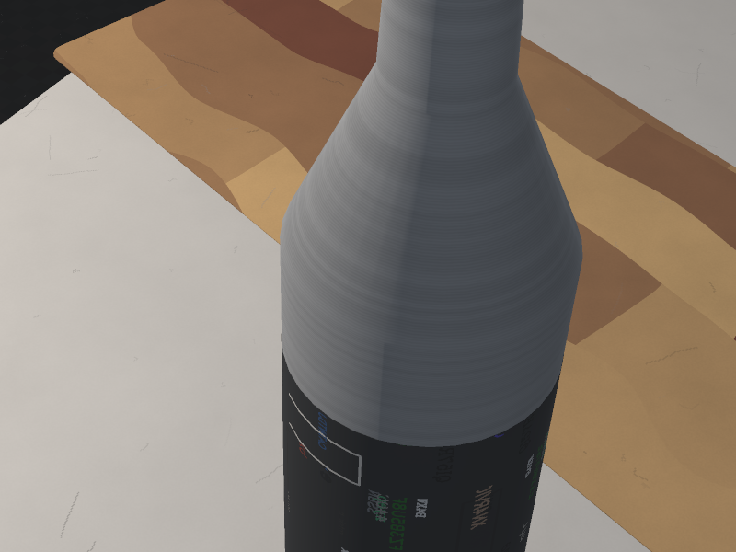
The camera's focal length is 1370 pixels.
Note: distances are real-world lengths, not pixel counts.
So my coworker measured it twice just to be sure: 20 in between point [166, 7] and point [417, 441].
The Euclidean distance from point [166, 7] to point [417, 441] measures 20 in.
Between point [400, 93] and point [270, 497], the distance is 11 in.
